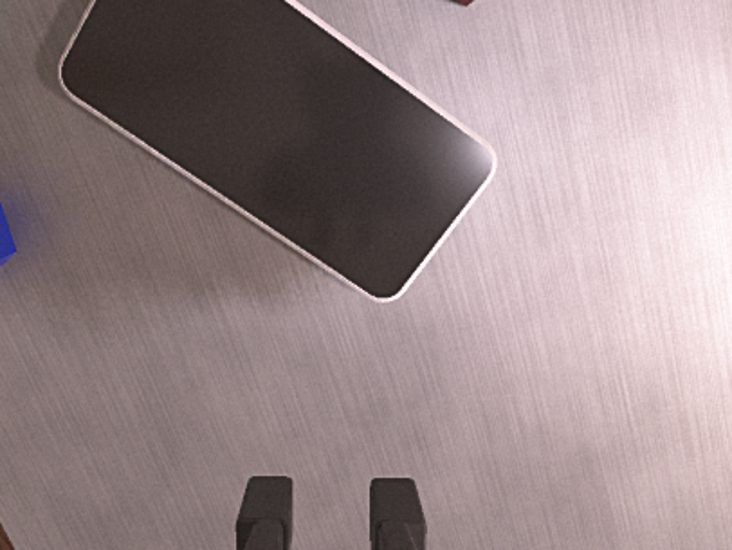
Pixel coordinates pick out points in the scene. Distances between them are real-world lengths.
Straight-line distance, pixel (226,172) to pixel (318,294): 57 millimetres.
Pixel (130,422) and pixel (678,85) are 239 millimetres apart.
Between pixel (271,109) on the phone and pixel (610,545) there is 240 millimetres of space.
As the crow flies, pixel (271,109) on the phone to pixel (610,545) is 240 millimetres.
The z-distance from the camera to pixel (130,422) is 251 millimetres.
